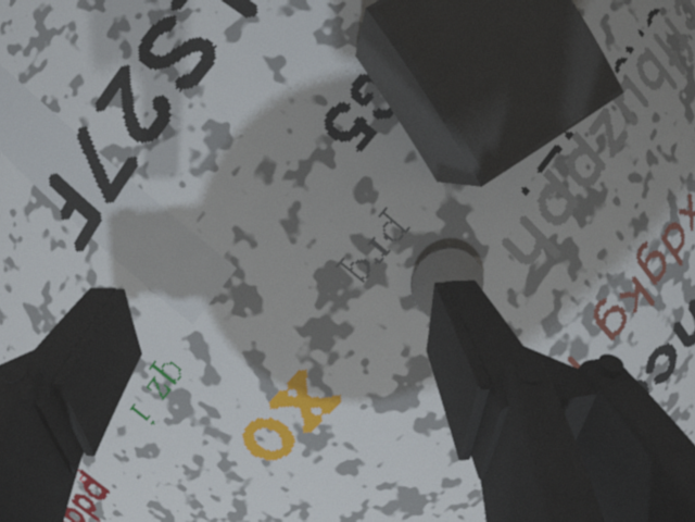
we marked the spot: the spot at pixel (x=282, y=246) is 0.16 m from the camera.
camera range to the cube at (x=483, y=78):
0.101 m.
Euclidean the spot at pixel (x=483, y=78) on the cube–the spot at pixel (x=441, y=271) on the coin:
0.076 m.
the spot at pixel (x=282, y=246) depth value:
0.16 m.
